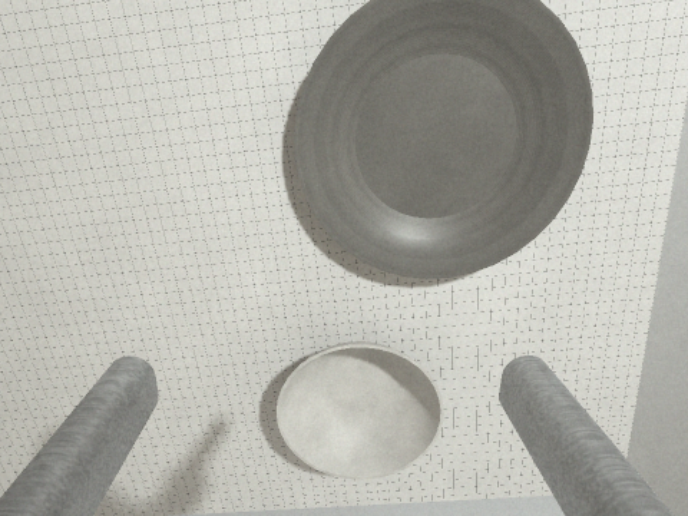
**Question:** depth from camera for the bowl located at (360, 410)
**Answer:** Estimated at 17.8 in.

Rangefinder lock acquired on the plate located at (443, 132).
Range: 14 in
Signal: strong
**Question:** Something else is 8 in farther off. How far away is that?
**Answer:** Going by the figure you gave, it's 22 in.

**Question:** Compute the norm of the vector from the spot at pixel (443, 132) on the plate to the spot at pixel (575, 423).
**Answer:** I get 11.9 in.

